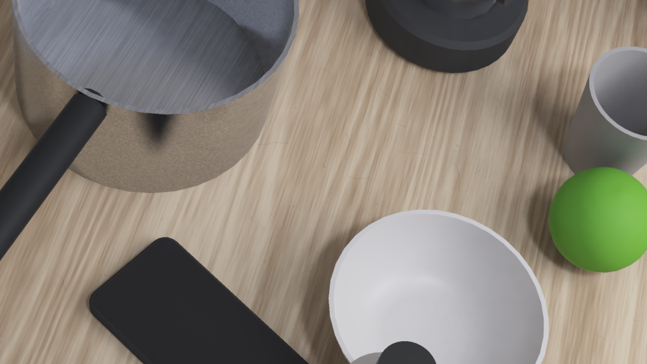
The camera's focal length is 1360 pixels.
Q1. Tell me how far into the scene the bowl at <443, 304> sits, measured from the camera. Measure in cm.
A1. 84.2 cm.

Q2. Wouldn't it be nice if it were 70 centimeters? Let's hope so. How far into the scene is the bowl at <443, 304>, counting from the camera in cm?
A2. 84.2 cm.

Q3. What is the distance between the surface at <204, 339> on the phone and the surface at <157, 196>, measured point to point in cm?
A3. 10.3 cm.

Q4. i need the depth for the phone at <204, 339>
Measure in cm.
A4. 79.5 cm.

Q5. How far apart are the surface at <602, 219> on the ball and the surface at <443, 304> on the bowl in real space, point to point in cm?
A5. 11 cm.

